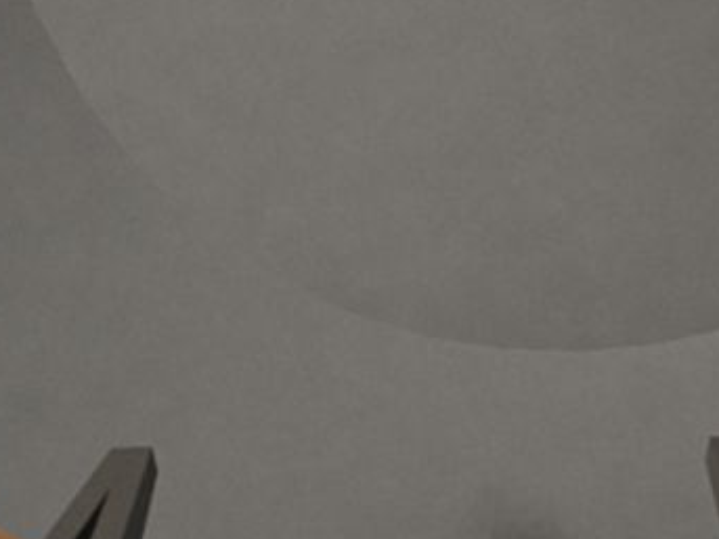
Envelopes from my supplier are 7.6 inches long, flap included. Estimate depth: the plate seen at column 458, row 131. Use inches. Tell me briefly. 5.3 inches or so.
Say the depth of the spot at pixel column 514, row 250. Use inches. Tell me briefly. Maybe 5.8 inches.
